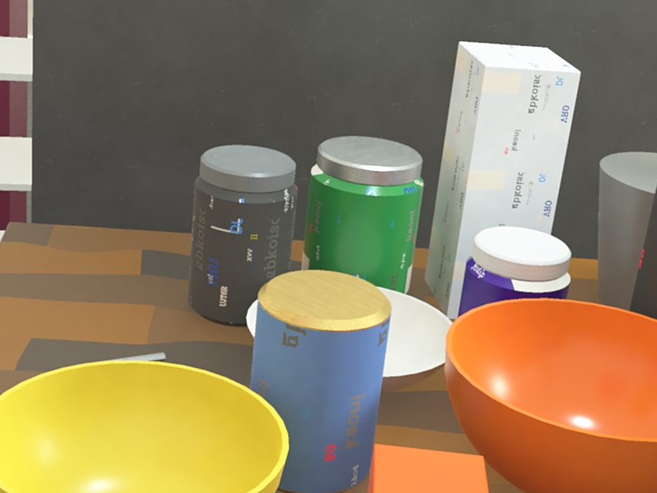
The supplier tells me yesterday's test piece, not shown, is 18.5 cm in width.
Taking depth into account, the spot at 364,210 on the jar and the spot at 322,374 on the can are 24.5 cm apart.
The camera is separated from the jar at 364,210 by 84.6 cm.
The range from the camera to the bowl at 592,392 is 75.4 cm.
